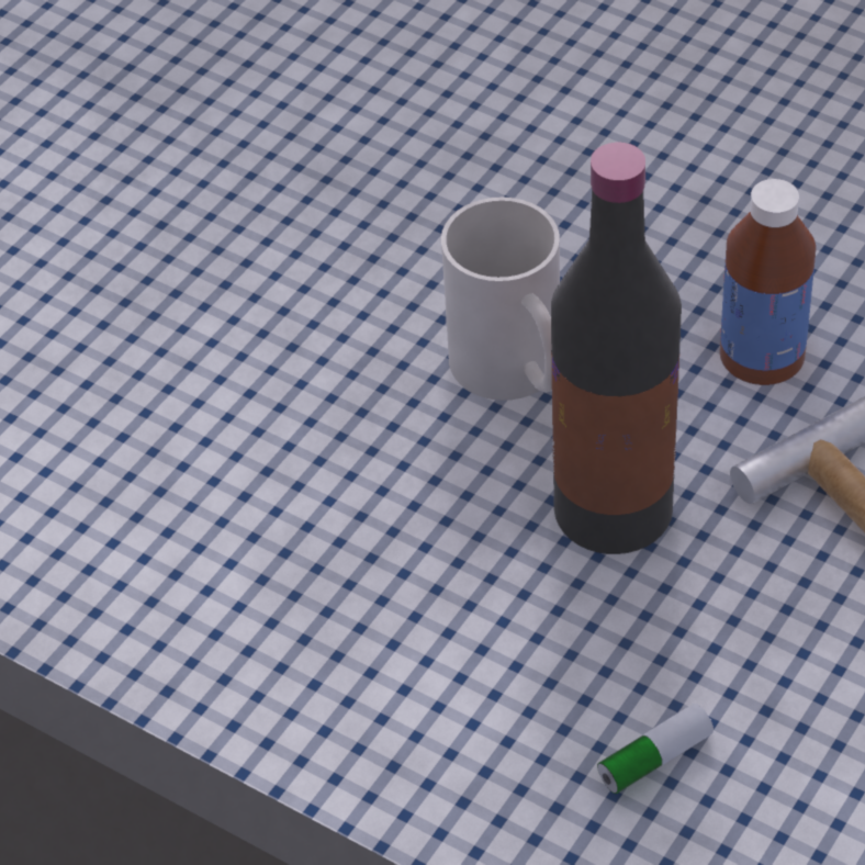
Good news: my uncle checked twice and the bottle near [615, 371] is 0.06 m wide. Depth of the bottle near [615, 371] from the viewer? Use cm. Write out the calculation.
Physical size ≈ 6.0 cm (your figure)
Edges: (551, 348), (678, 348)
Apparent size = 678 - 551 = 127 px
Focal length ≈ 2460 px
Depth = focal length × physical size / apparent size = 2460 × 6.0 / 127 = 116.2 cm
